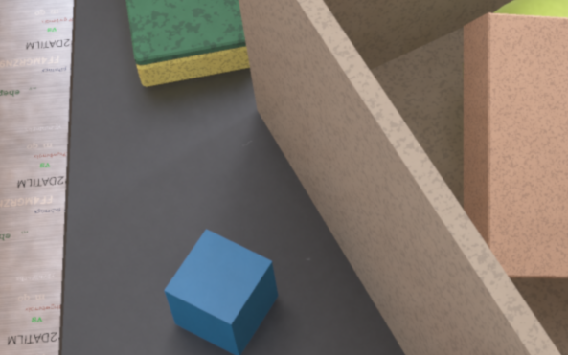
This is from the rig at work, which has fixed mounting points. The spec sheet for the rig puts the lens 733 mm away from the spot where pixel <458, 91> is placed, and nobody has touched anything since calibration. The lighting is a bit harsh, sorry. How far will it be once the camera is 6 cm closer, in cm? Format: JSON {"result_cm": 67.3}
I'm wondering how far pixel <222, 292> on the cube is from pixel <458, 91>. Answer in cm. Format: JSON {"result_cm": 16.8}
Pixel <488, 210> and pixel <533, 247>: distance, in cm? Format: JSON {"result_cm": 2.4}
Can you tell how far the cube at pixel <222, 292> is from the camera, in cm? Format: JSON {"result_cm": 65.1}
